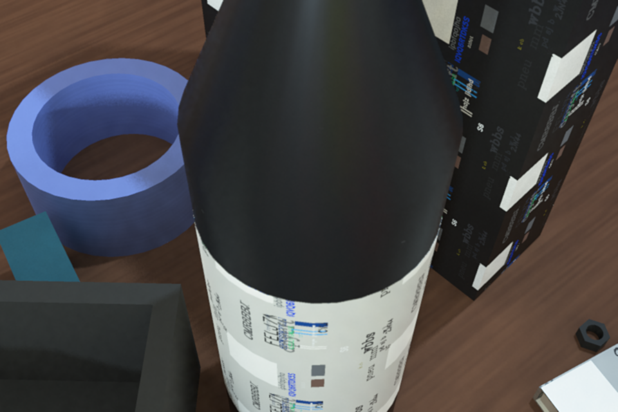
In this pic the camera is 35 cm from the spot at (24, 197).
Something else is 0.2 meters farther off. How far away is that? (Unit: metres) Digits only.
0.55
